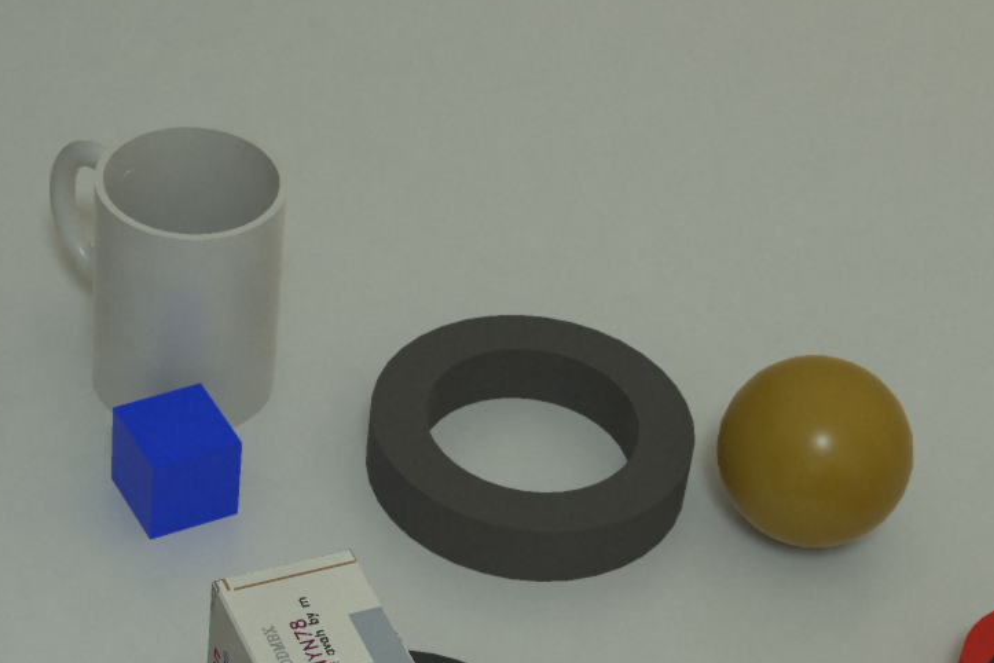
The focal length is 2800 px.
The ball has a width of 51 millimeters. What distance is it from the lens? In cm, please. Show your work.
Physical span = 5.1 cm (as stated)
Endpoints: (716, 451), (913, 451)
Apparent span = 913 - 716 = 197 px
Distance = focal length * physical span / apparent span = 2800 * 5.1 / 197 = 72.5 cm
